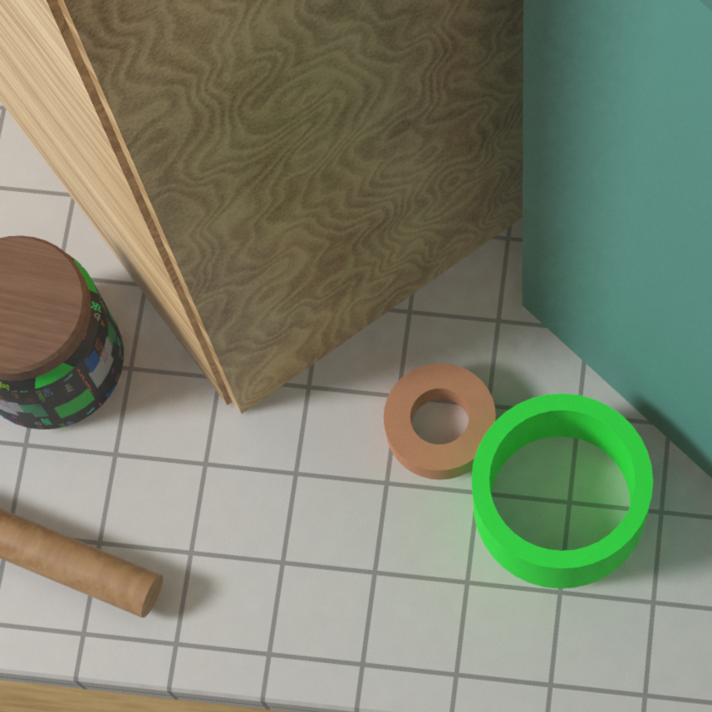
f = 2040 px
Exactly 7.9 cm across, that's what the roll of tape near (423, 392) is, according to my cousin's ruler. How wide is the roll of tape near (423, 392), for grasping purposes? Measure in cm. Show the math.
Actual size ≈ 7.9 cm (given)
Answer: 7.9 cm
